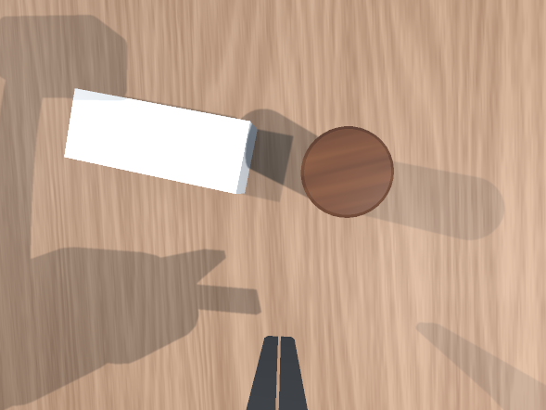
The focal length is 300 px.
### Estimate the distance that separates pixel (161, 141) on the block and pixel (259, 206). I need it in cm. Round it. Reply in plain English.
Estimated: 7 centimeters.

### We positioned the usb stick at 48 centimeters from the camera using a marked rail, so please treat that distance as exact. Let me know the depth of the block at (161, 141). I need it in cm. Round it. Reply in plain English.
About 17 centimeters from the camera.

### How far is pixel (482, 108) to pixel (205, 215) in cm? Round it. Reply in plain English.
I get 18 centimeters.

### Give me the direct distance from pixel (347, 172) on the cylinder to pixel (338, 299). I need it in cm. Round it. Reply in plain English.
My estimate is 10 centimeters.

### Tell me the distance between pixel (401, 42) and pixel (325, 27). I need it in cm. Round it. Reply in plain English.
Looks like 5 centimeters.

